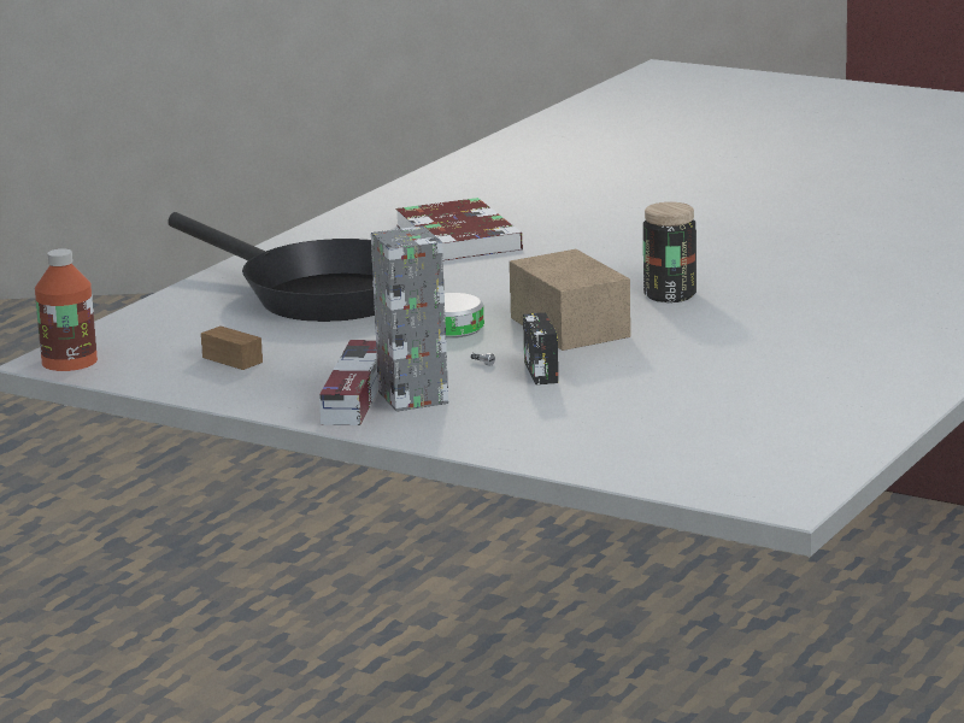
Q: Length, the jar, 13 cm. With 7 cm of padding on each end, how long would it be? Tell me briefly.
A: Going by the figure you gave, it's 27 cm.
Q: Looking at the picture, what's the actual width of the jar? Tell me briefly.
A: 7 cm wide.
